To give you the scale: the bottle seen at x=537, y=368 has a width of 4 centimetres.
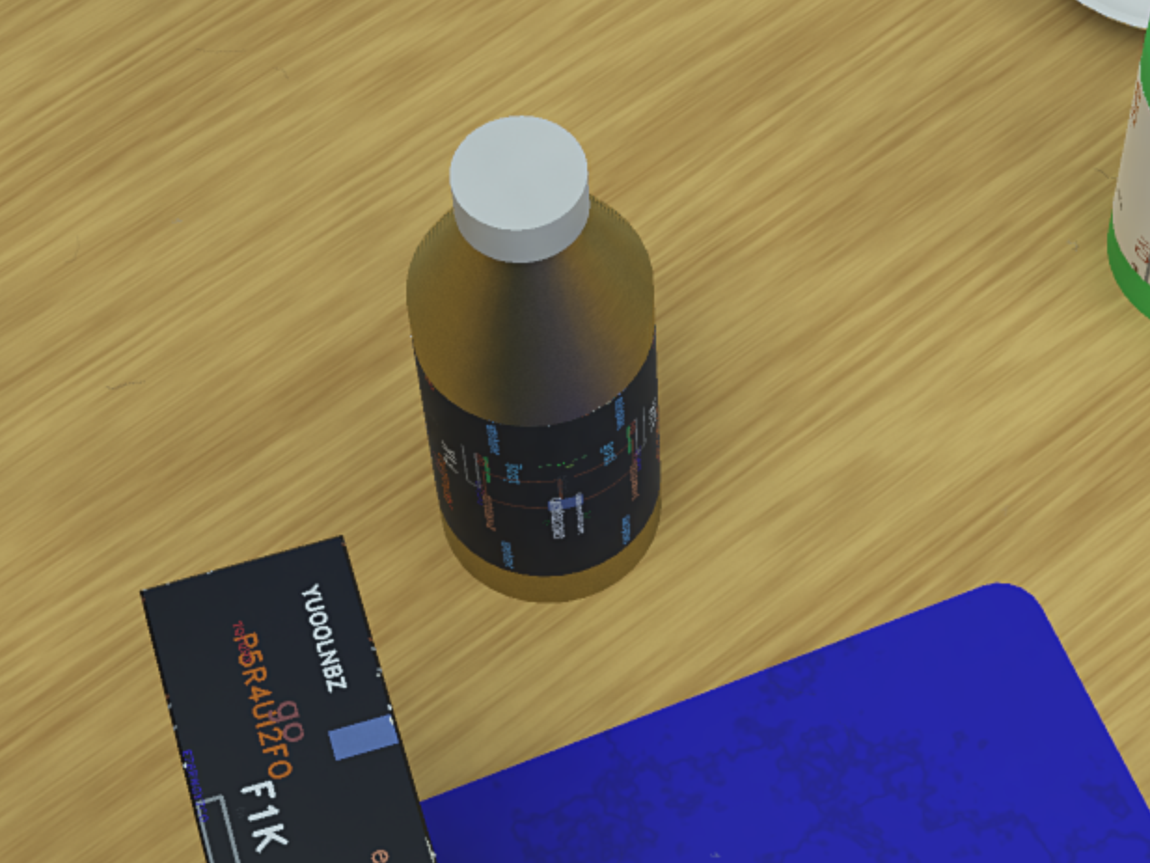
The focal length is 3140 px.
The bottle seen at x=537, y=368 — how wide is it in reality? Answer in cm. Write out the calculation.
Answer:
Physical span: about 4.0 cm (your figure)
Answer: 4.0 cm
